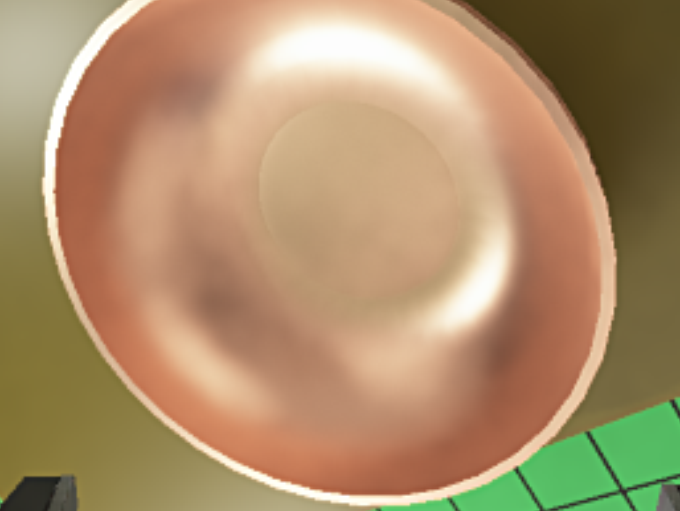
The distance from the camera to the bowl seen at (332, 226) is 292 mm.
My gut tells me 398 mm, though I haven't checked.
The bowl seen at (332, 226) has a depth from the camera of 292 mm.
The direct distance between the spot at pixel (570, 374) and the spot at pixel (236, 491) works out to 156 mm.
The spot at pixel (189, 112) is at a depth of 282 mm.
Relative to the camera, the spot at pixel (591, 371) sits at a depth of 238 mm.
